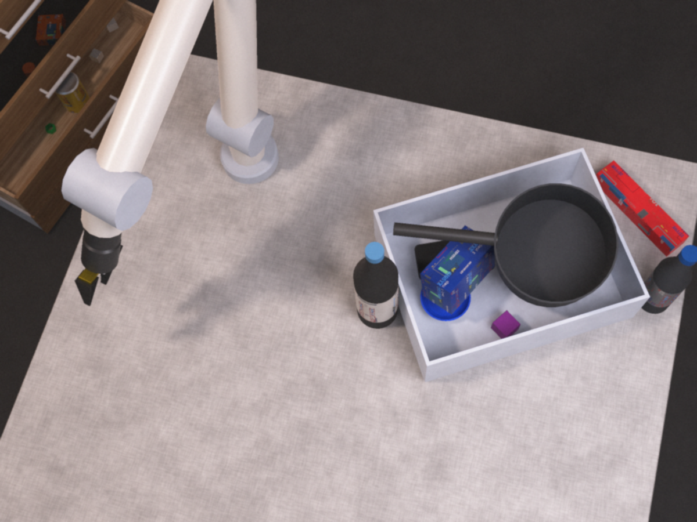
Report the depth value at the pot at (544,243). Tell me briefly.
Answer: The distance from the camera to the pot at (544,243) is 5.4 feet.
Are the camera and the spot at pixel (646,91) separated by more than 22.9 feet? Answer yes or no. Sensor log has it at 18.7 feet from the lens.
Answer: No
